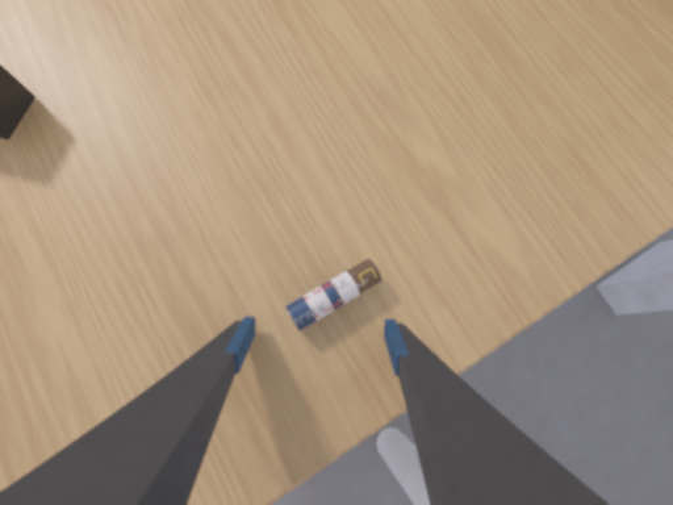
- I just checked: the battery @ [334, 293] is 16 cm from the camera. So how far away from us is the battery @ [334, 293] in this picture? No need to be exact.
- 16 cm
